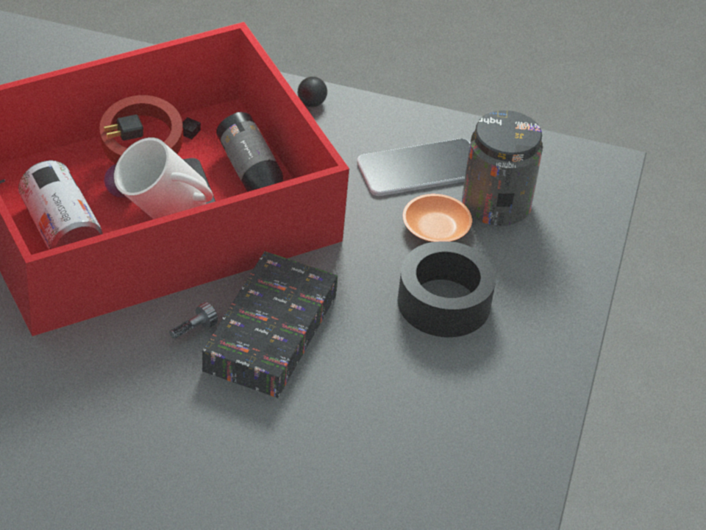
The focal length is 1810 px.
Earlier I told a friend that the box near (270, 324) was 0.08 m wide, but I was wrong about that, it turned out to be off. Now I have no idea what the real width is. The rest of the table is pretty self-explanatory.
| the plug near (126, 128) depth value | 2.21 m. |
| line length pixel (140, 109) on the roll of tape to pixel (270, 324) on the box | 0.37 m. |
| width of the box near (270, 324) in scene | 0.1 m. |
